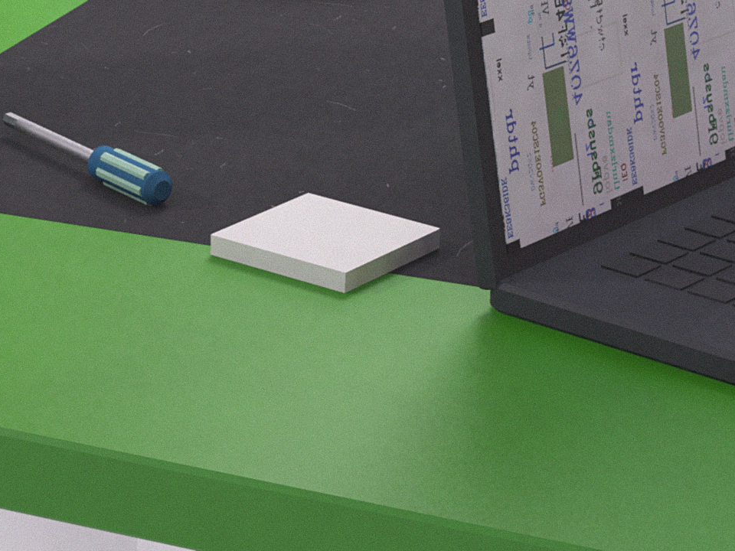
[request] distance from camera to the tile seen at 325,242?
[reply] 115.2 centimetres.
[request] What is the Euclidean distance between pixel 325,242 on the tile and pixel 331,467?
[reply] 18.7 centimetres.
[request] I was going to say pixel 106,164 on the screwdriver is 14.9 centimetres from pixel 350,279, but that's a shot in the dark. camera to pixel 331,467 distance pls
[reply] 98 centimetres.
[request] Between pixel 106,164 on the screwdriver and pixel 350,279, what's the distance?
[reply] 14.3 centimetres.
